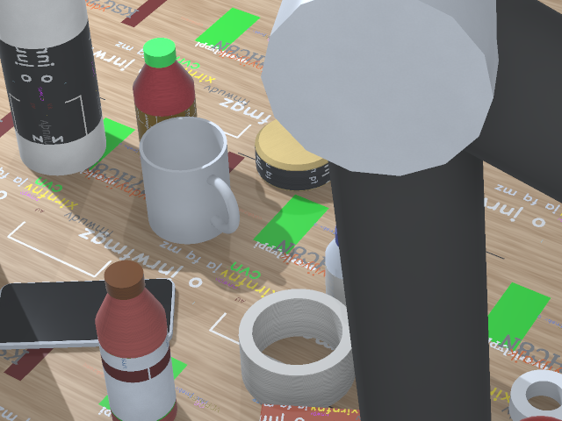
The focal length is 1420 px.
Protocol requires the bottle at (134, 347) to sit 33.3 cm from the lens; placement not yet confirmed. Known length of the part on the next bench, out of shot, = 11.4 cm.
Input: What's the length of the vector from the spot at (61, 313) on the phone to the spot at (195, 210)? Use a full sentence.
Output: The Euclidean distance from the spot at (61, 313) on the phone to the spot at (195, 210) measures 15.5 cm.
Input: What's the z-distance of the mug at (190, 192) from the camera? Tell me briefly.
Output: The camera depth at the mug at (190, 192) is 130 cm.
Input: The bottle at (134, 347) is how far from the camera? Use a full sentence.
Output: The range from the camera to the bottle at (134, 347) is 110.2 cm.
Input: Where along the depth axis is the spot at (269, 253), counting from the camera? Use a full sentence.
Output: The distance from the camera to the spot at (269, 253) is 133 cm.
